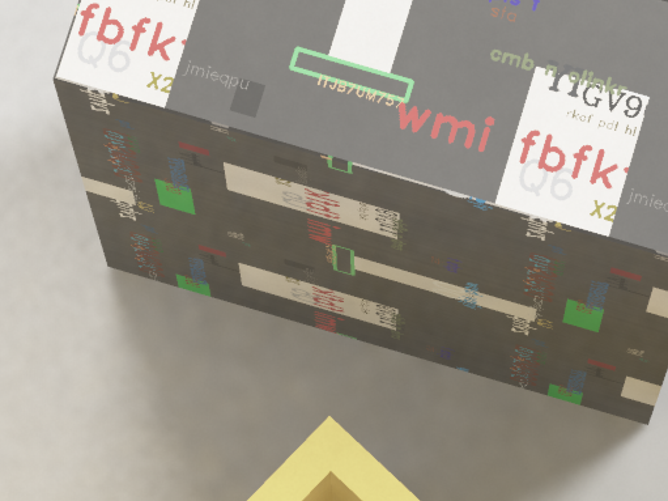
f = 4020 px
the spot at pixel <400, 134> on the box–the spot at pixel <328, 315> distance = 18.7 centimetres.
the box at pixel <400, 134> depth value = 99.1 centimetres.
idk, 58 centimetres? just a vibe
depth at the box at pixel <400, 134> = 99.1 centimetres.
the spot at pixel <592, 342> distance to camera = 110 centimetres.
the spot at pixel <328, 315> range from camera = 117.1 centimetres.
